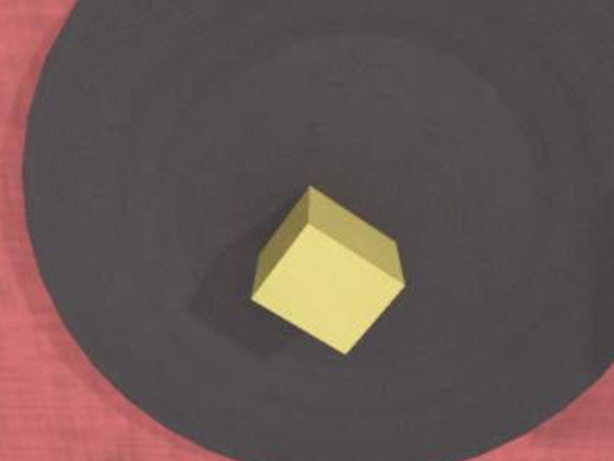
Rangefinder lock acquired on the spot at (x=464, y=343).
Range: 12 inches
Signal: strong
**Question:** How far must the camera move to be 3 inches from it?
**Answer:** 9 inches

